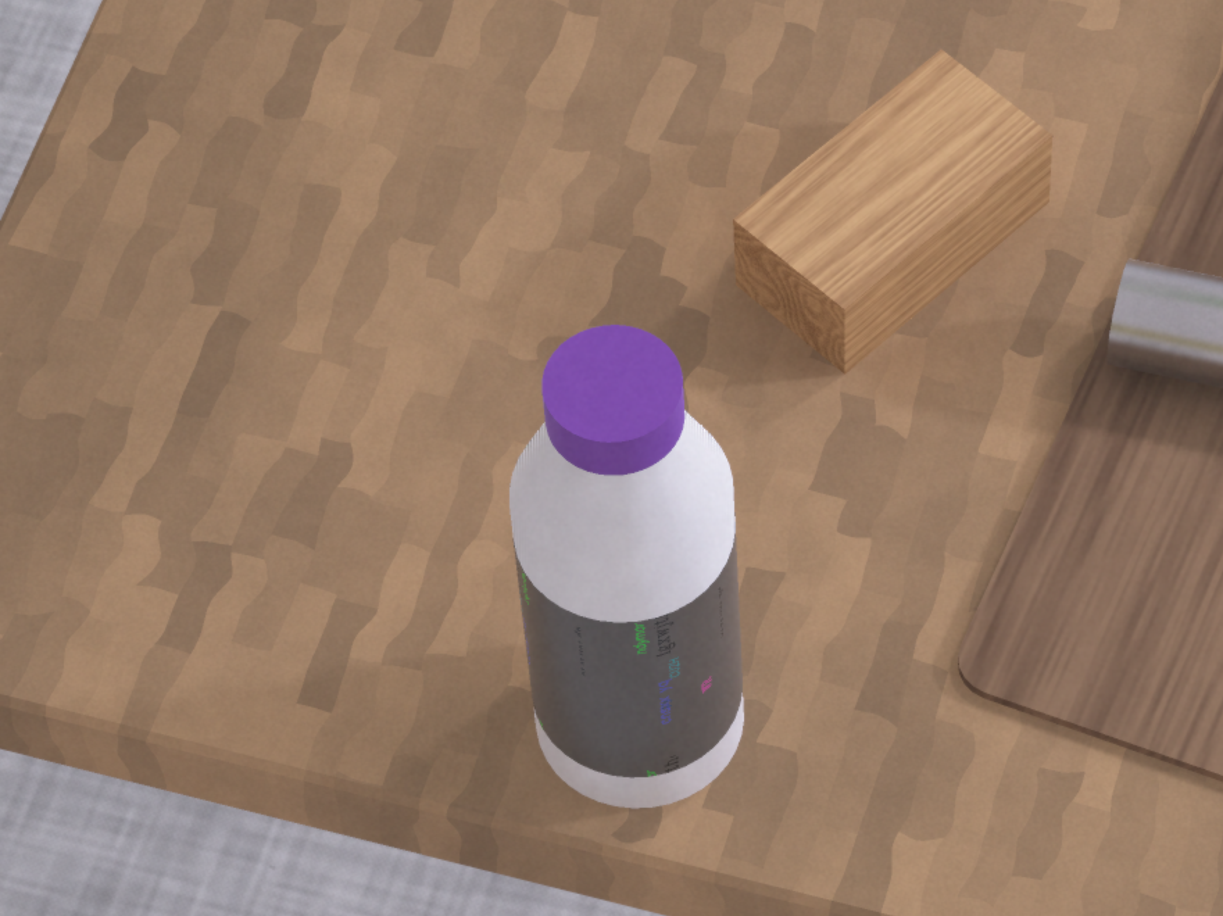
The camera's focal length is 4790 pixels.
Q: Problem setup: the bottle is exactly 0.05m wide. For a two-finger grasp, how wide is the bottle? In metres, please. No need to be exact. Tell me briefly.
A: Edge to edge, the bottle spans 0.05m.
